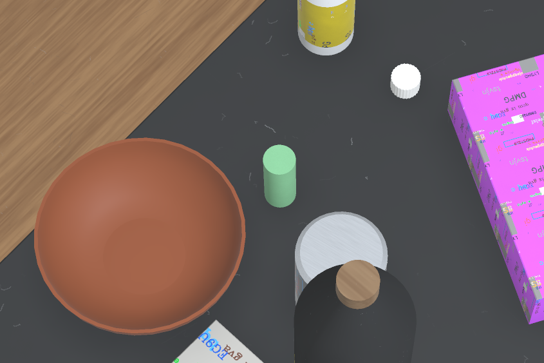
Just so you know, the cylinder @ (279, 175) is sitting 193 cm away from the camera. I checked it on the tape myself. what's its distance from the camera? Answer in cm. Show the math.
Depth = 193.0 cm, as given
There's nothing to calculate: the depth is 193.0 cm.
